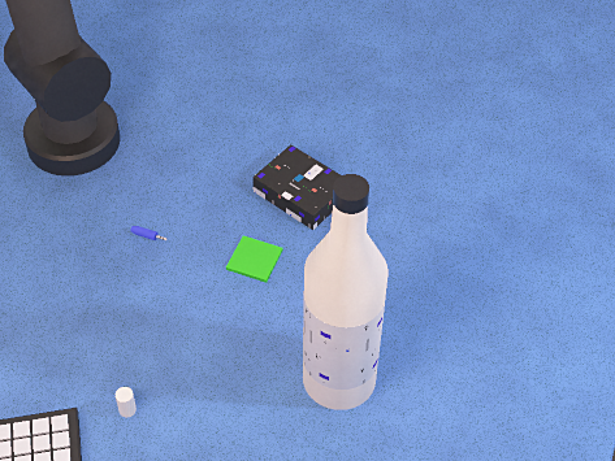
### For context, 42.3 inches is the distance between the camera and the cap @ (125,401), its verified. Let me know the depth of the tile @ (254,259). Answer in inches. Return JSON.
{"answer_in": 48.1}

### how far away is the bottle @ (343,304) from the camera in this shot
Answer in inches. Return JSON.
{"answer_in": 37.9}

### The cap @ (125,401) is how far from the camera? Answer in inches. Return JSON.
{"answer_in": 42.3}

